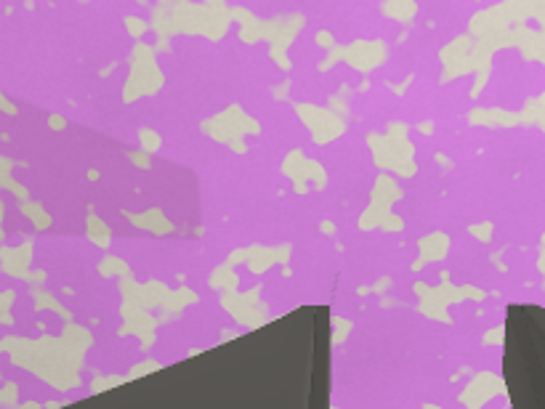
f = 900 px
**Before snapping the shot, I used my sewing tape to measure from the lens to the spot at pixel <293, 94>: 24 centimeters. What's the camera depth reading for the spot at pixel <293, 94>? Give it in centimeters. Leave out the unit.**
24

